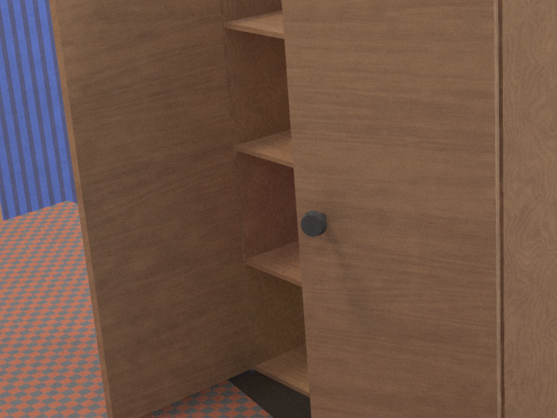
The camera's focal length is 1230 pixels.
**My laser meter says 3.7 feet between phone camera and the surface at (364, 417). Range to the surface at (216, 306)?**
4.3 feet.

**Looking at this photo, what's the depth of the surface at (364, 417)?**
3.7 feet.

